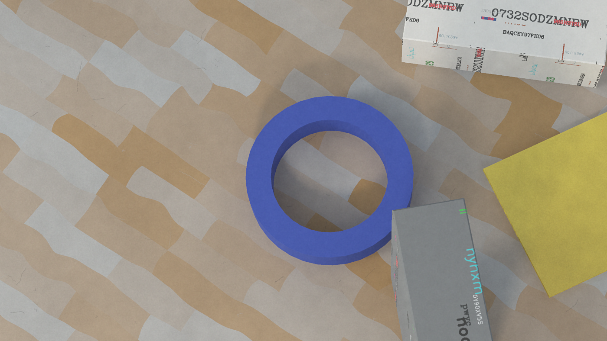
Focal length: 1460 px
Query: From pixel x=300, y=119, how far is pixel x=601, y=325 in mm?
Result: approx 235 mm
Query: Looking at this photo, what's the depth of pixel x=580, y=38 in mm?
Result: It's about 939 mm away.
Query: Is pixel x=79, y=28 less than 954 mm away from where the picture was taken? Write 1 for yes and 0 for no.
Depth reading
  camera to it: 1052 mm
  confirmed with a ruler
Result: 0.
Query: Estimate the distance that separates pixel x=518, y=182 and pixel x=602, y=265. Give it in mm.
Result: 80 mm
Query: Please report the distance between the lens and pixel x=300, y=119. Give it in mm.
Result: It's 998 mm away.
